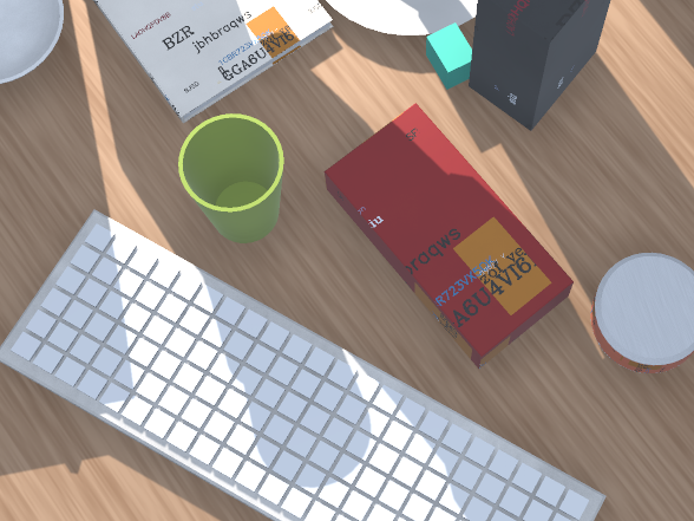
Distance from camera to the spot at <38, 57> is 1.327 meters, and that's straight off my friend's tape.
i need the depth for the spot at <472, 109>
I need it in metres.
1.317 meters
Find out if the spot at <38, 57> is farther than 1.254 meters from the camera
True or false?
True
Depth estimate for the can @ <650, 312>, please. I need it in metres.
1.22 meters
